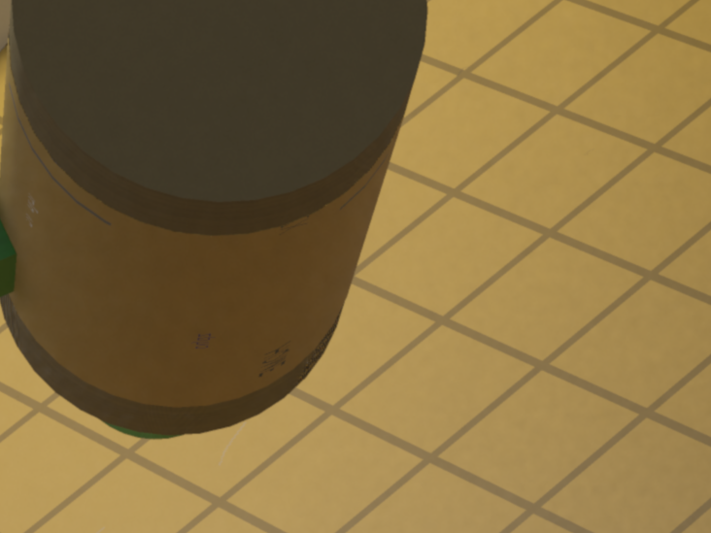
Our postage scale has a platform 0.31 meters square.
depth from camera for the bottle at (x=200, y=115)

around 0.624 meters

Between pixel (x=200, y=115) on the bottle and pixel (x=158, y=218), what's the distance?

around 0.017 meters

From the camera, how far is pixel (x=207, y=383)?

around 0.707 meters

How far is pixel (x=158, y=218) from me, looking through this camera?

around 0.631 meters

